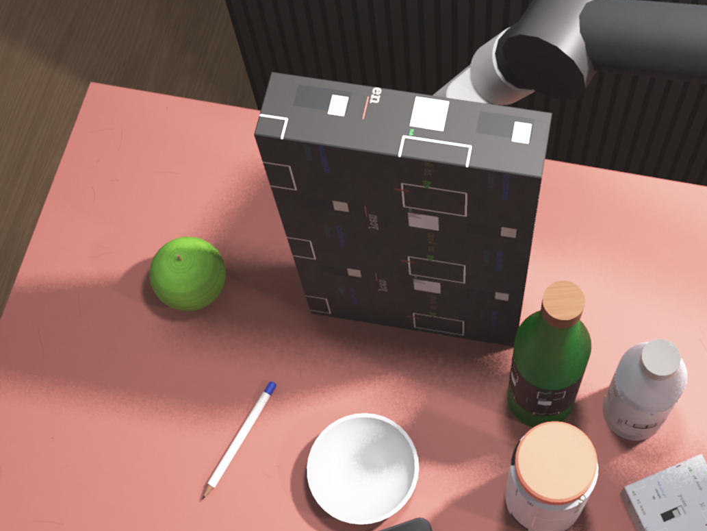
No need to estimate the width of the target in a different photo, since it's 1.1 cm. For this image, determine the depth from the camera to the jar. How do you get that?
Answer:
Physical span ≈ 6.6 cm
Edges: (511, 458), (588, 497)
Span in the image = √((588 - 511)² + (497 - 458)²) = 86 px
Focal length ≈ 1130 px
Distance from the camera = focal length · physical span / span in the image = 1130 · 6.6 / 86 = 86.7 cm
